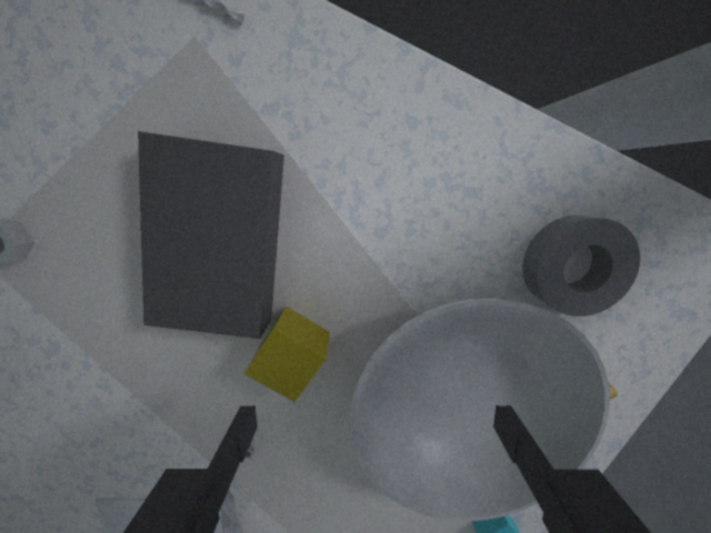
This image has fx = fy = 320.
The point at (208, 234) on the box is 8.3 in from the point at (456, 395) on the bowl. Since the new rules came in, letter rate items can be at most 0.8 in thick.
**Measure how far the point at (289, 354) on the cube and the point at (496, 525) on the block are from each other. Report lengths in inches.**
Straight line: 9.4 in.

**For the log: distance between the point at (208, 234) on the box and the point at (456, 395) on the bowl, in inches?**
It comes to 8.3 in.

